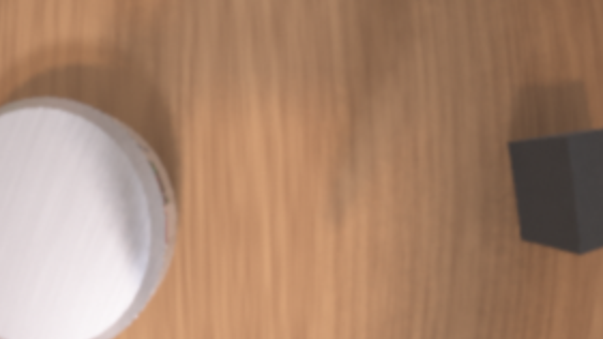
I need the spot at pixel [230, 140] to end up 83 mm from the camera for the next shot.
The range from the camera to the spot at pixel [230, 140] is 169 mm.
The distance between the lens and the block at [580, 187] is 144 mm.
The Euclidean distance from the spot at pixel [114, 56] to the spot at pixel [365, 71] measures 94 mm.
